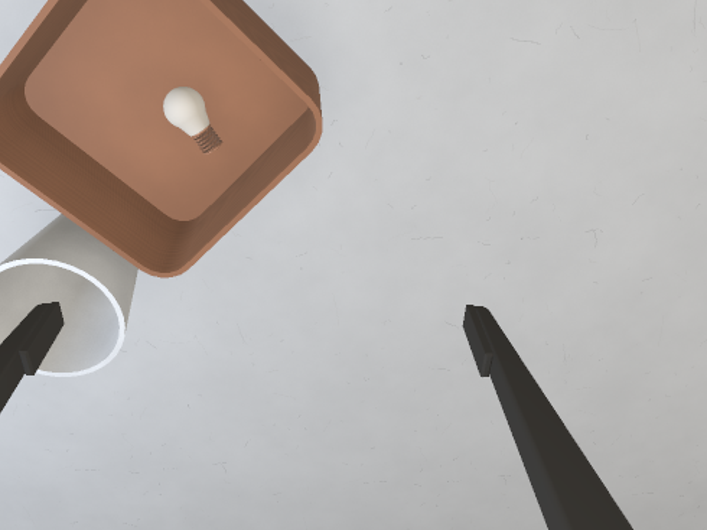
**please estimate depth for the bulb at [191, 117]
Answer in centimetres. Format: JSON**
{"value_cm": 32.6}

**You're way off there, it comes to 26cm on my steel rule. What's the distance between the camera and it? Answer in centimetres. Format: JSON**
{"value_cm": 26}

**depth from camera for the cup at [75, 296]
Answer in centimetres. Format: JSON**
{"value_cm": 29.7}

